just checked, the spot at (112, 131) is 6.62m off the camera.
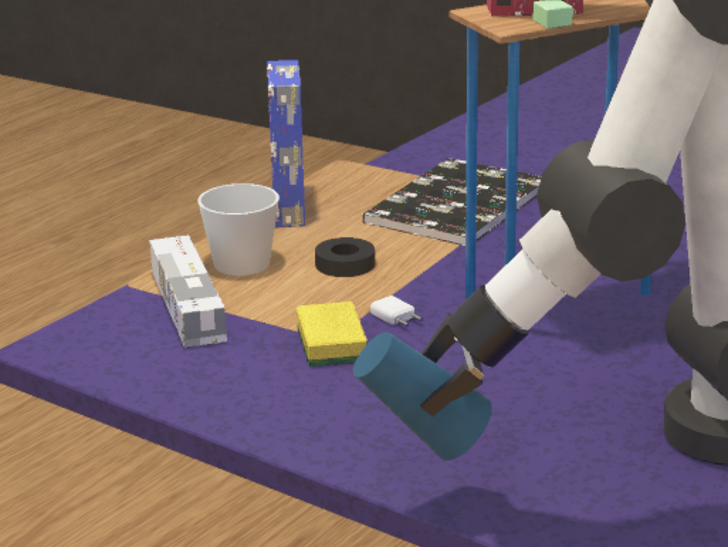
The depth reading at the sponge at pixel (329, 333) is 2.28m.
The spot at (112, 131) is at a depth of 6.62m.
